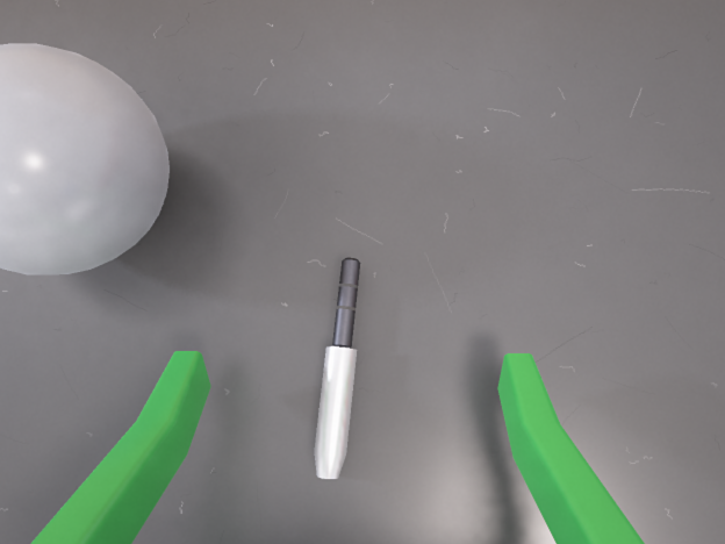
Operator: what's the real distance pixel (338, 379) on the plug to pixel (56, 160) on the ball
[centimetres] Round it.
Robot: 10
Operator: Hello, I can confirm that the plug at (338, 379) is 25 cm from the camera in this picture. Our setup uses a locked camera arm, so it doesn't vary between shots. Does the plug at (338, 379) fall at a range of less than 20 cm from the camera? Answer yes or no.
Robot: No.
